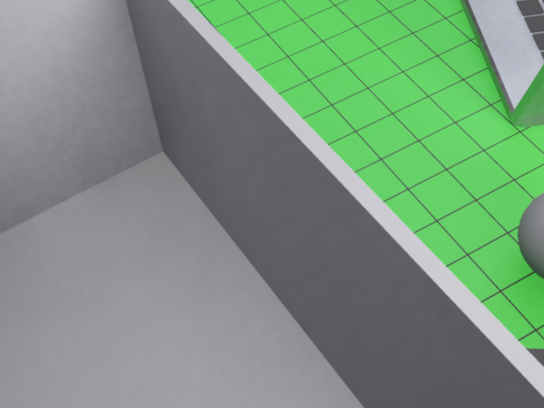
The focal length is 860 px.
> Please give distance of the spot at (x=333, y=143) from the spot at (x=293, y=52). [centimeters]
~9.6 centimetres
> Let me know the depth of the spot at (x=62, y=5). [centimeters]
~45.7 centimetres
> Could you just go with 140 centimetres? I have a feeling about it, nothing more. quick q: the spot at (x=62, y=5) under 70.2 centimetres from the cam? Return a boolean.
True
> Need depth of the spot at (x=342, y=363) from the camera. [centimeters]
~44.9 centimetres
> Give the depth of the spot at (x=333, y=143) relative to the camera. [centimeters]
~57.5 centimetres
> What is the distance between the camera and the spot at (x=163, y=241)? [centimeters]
~53 centimetres
